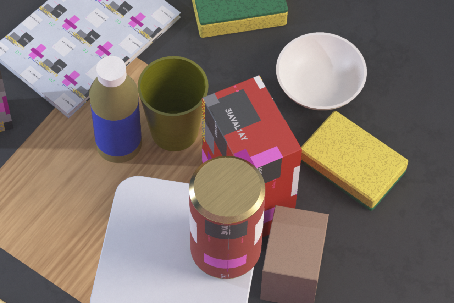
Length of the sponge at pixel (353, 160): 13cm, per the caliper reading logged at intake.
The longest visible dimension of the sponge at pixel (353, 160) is 13cm.
